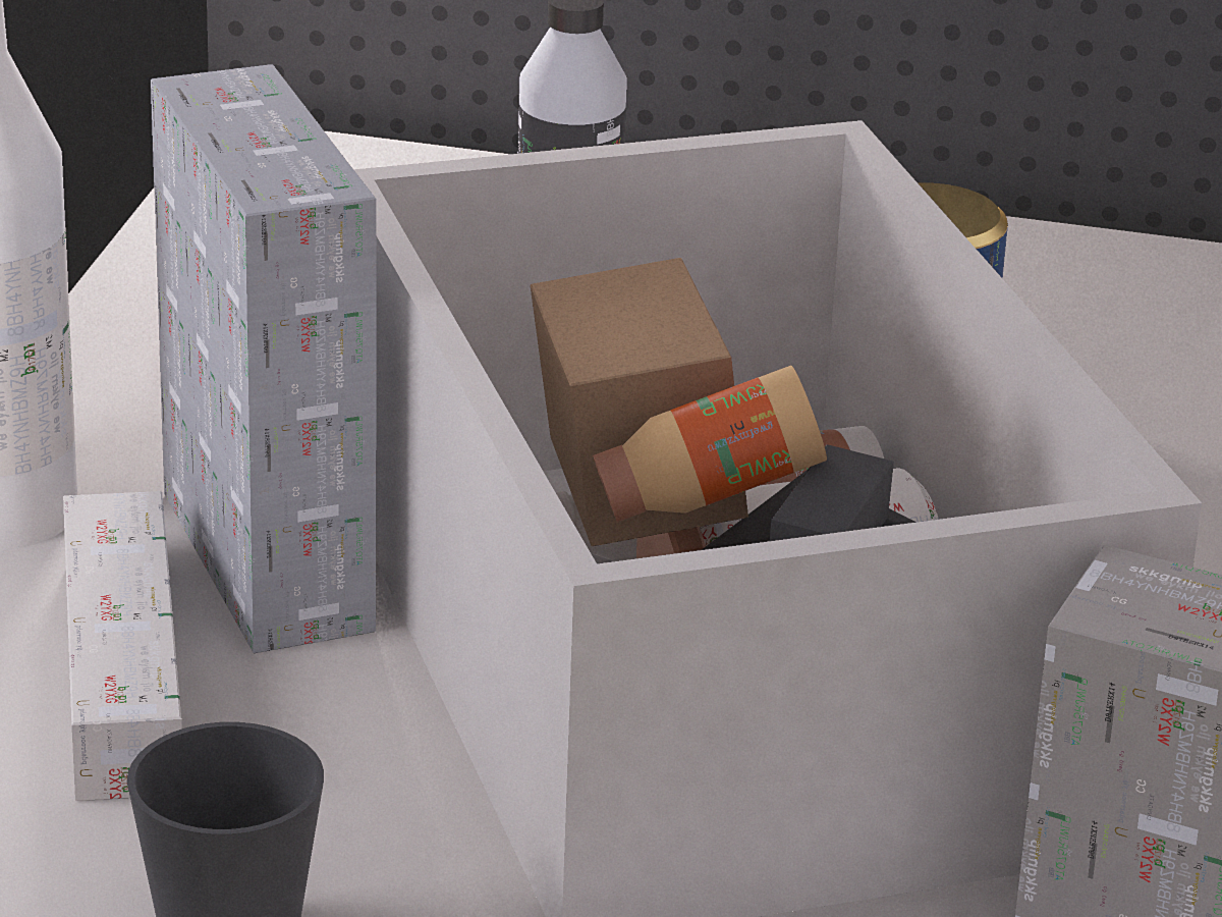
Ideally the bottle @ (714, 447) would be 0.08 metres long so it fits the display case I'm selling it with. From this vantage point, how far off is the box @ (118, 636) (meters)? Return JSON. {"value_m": 1.52}
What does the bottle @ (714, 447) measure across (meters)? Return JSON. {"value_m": 0.04}
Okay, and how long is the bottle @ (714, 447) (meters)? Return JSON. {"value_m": 0.09}
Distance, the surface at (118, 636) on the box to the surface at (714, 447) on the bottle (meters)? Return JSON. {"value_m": 0.27}
